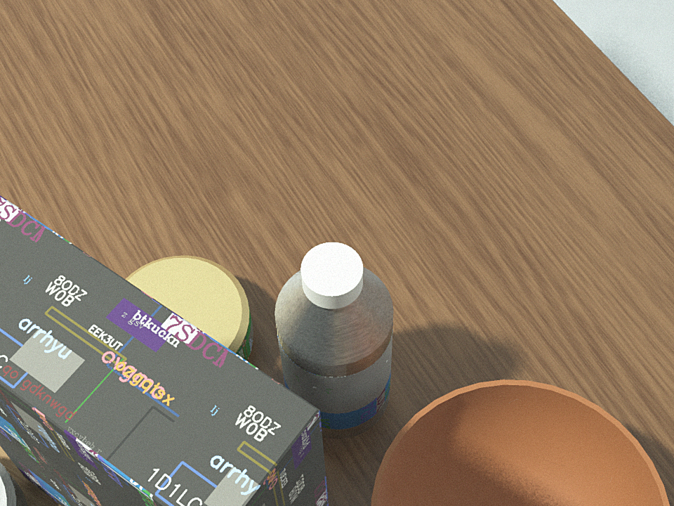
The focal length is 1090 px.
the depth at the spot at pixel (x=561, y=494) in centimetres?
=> 60.5
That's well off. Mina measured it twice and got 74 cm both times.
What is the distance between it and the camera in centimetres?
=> 74
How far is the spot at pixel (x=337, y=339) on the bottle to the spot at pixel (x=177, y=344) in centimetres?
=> 16.1
